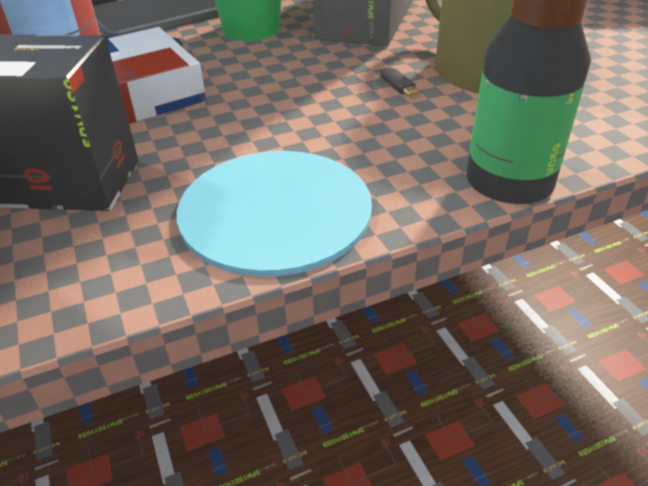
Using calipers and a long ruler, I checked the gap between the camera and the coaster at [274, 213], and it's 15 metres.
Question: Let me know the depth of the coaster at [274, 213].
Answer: I think there's been a mix-up: it looks like 0.295 metres, not 15 metres.

